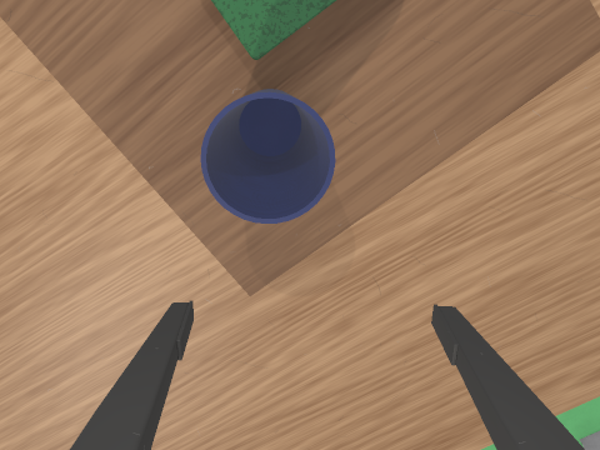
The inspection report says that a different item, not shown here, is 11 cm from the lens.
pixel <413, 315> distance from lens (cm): 45.4
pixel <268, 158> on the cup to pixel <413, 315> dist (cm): 17.9
